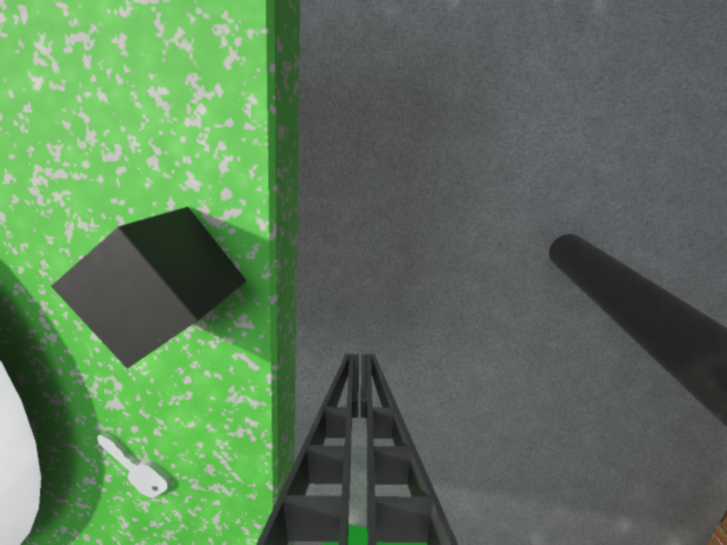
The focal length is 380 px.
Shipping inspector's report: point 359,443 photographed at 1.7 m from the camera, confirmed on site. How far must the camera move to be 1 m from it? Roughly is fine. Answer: 0.7 m.
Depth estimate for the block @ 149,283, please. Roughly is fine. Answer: 0.15 m.
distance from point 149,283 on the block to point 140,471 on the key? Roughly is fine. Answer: 0.18 m.
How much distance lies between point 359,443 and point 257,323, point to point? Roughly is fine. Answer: 1.67 m.
